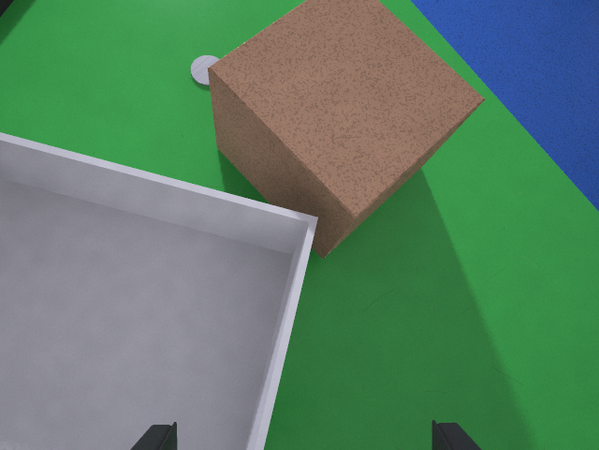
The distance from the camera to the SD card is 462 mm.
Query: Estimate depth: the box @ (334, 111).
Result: ~208 mm
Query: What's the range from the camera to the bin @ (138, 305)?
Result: ~249 mm
